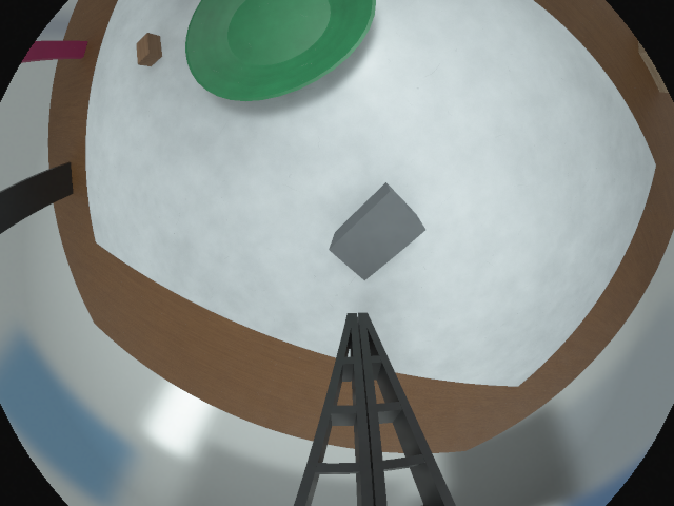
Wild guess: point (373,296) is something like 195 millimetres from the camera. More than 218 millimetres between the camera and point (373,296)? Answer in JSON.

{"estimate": true}

